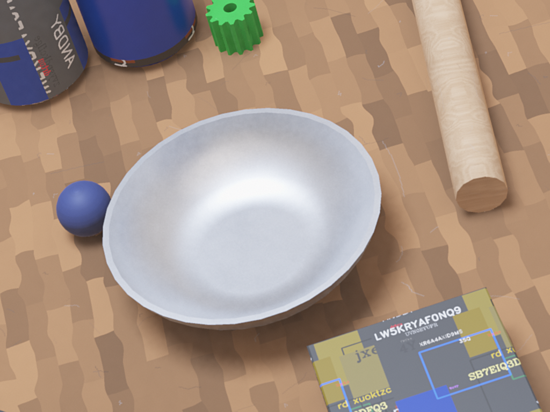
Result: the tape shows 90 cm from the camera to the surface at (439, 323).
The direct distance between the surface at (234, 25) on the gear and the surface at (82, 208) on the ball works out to 17.7 cm.
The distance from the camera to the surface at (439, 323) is 90 cm.
